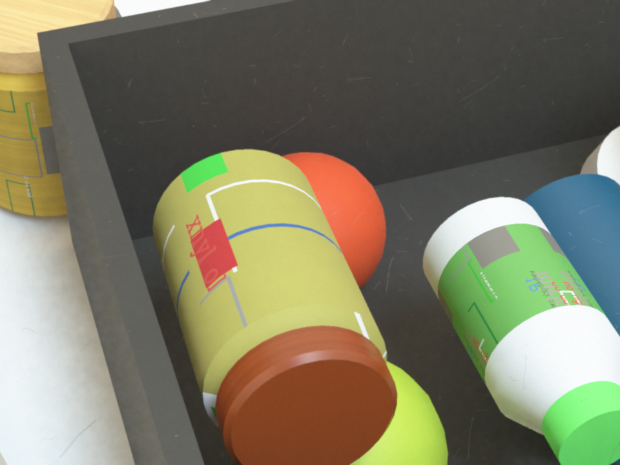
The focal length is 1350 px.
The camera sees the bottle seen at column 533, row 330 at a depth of 44.9 cm.
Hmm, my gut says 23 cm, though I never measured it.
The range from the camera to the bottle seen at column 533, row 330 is 44.9 cm.
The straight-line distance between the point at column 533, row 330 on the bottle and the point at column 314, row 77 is 18.1 cm.
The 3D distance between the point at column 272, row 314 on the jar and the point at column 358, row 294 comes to 3.8 cm.
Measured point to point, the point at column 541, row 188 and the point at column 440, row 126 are 9.5 cm apart.
